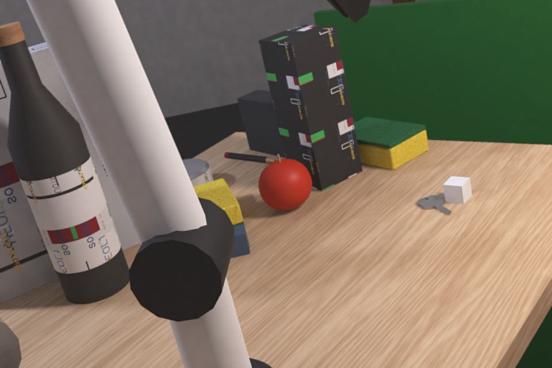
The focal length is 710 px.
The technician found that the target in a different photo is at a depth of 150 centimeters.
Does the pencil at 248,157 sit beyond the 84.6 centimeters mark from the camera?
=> Yes
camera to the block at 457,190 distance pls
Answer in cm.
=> Roughly 79.9 centimeters
